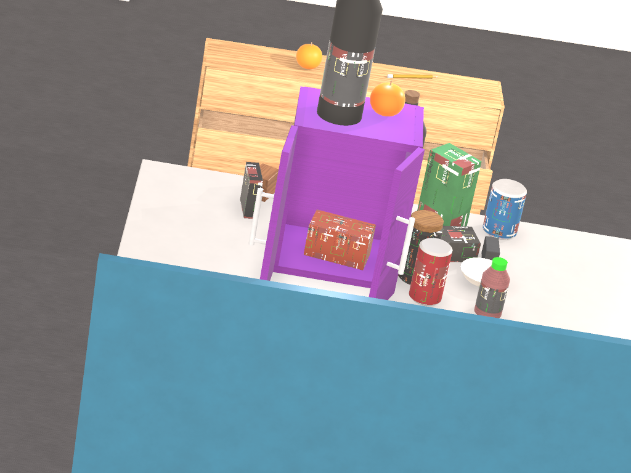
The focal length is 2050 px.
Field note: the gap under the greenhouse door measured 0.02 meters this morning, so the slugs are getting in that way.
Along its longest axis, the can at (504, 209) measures 0.12 meters.
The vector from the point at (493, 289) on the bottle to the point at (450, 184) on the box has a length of 0.3 meters.
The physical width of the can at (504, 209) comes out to 0.07 meters.
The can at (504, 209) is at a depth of 4.27 meters.
